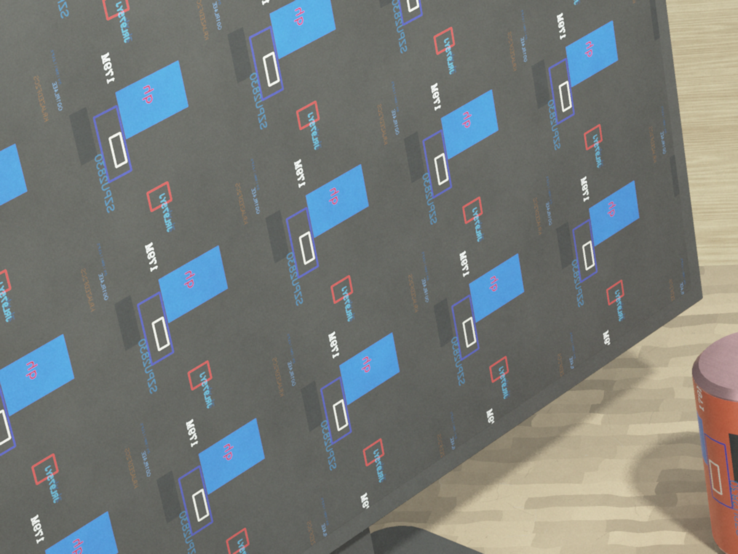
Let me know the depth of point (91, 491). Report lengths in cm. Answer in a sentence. It's about 121.7 centimetres away.
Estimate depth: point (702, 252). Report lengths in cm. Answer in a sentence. It's roughly 312.8 centimetres from the lens.
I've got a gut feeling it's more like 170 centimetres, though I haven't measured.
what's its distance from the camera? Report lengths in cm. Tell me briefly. 312.8 centimetres.
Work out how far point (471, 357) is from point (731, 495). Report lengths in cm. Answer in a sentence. I'd say 15.7 centimetres.
